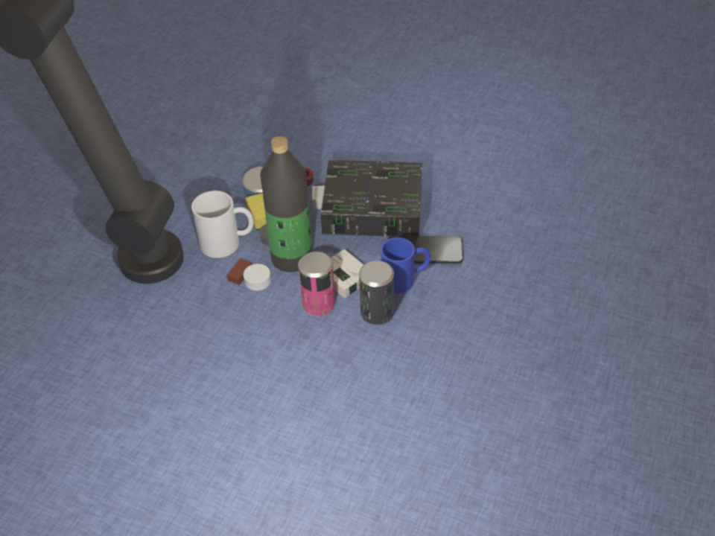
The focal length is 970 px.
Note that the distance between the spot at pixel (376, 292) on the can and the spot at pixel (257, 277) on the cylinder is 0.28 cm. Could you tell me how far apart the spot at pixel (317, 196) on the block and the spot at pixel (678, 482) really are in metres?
Approximately 0.94 meters.

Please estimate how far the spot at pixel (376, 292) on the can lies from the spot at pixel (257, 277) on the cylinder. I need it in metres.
0.28 cm can't be right. It looks like about 0.28 meters.

